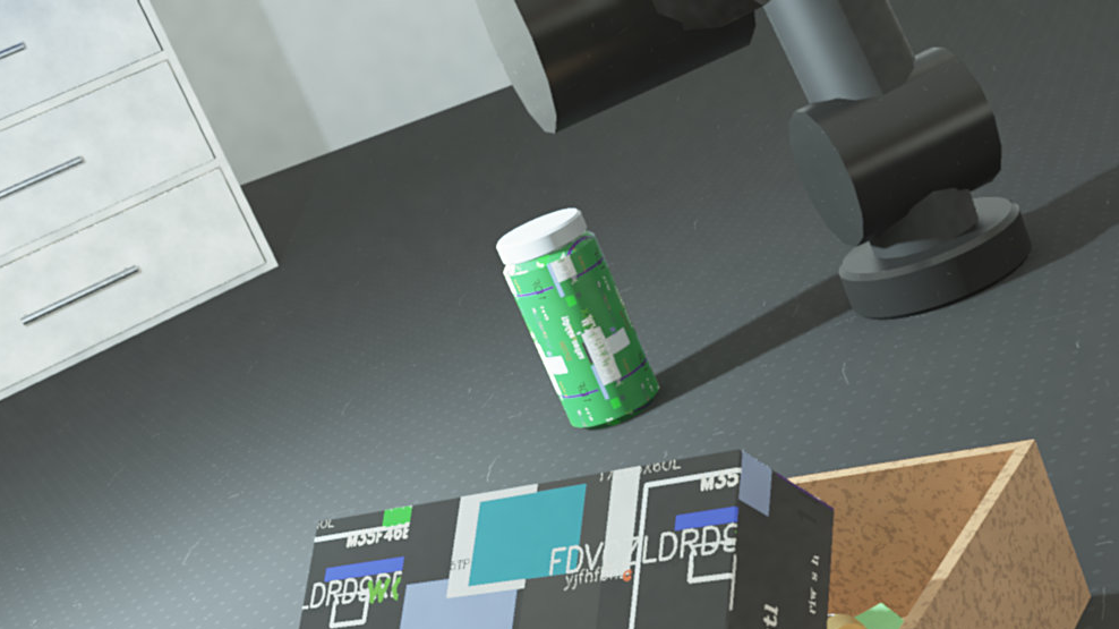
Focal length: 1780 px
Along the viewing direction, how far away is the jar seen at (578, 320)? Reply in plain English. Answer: Relative to the camera, the jar seen at (578, 320) sits at a depth of 1.19 meters.
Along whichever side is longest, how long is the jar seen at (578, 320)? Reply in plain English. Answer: The true length of the jar seen at (578, 320), not its pixel size, is 0.148 meters.
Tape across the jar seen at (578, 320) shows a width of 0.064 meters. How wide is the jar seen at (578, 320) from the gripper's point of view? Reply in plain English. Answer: The width across the jar seen at (578, 320) works out to 0.064 meters.
